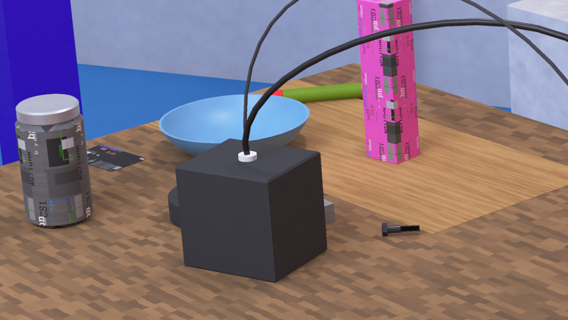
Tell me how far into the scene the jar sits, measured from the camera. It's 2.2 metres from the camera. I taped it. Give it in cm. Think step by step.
Distance from the camera = 220.0 cm (as stated)
Answer: 220.0 cm
